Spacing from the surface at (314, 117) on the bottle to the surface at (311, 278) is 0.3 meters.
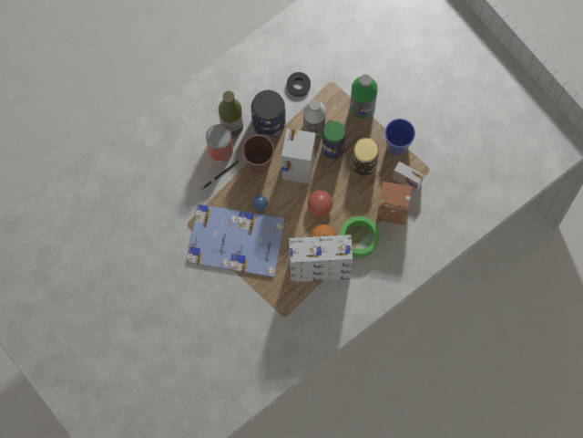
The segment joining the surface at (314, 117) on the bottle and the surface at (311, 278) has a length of 0.3 meters.
